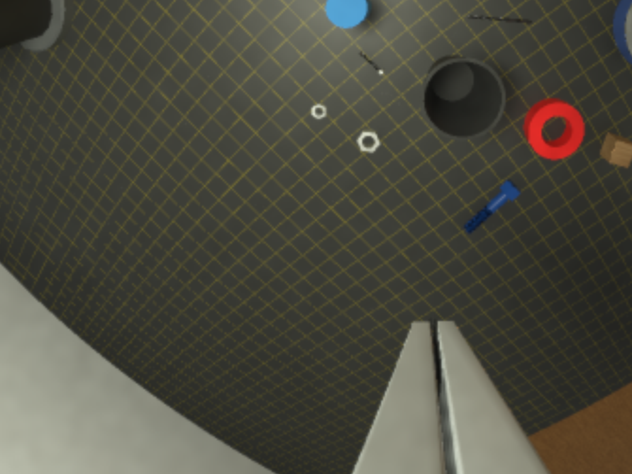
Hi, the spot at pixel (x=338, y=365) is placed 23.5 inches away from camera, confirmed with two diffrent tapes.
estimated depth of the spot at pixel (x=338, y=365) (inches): 23.5
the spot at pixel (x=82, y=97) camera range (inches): 17.9
